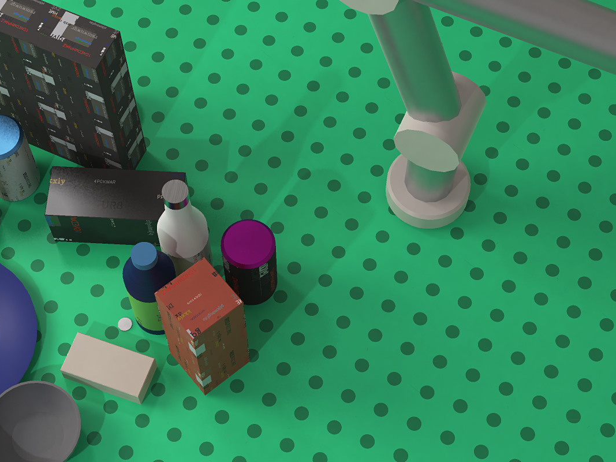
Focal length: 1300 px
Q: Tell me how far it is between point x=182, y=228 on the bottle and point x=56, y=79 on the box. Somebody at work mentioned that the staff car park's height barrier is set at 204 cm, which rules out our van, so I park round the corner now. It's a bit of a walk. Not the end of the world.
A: 24 cm
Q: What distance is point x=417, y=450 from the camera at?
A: 157 cm
